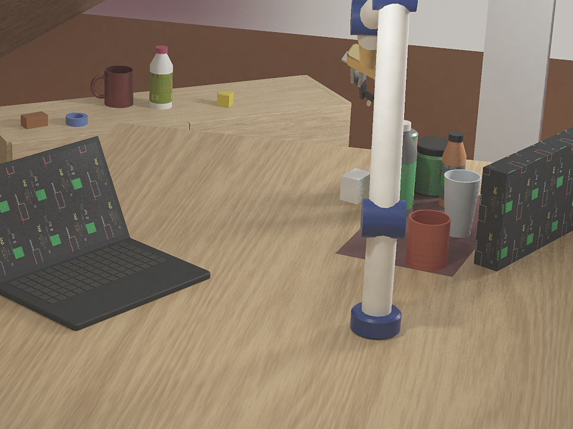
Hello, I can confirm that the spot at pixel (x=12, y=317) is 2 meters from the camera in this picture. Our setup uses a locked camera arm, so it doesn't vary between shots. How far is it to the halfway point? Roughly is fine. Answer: 1 meter
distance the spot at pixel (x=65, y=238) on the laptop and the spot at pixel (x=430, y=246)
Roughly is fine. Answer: 0.5 meters
